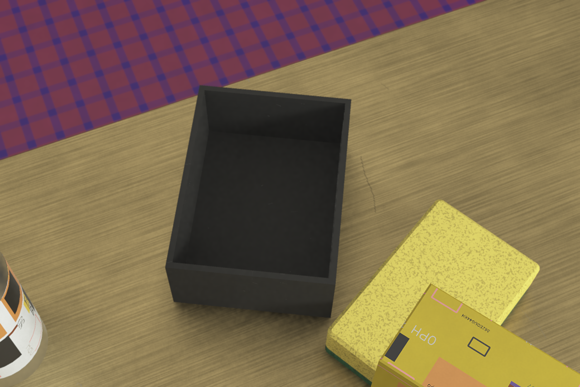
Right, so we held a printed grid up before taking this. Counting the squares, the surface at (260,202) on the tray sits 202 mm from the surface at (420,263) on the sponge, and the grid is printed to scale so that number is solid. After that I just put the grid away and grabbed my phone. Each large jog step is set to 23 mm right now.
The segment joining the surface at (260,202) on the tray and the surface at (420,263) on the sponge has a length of 202 mm.
